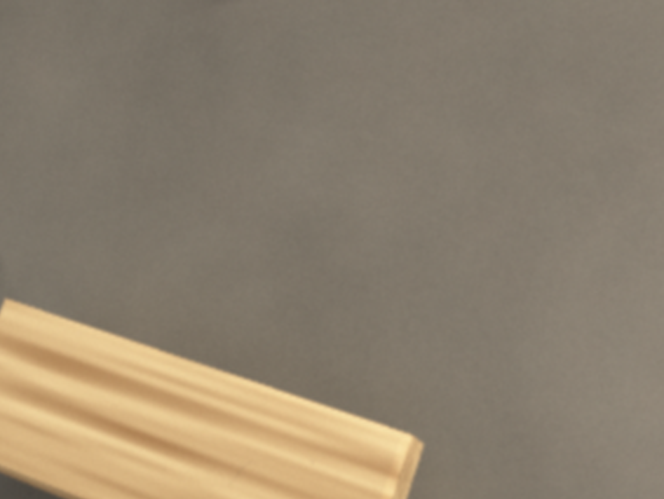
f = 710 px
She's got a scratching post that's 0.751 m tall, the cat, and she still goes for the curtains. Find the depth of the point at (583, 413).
0.103 m.

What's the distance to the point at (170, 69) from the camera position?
0.143 m.

